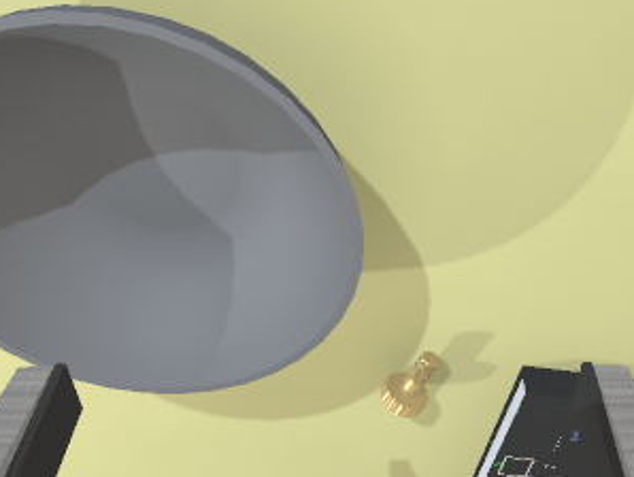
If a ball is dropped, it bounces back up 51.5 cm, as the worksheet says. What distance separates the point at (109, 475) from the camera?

About 37.3 cm

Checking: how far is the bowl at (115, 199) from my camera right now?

About 26.2 cm

